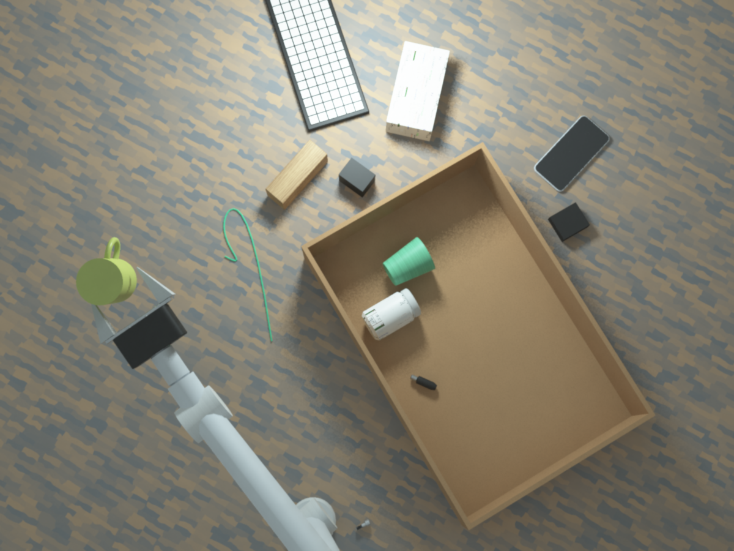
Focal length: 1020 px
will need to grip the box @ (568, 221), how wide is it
0.07 m

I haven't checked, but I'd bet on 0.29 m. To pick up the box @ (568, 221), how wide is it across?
0.07 m

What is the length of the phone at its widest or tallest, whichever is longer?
0.16 m

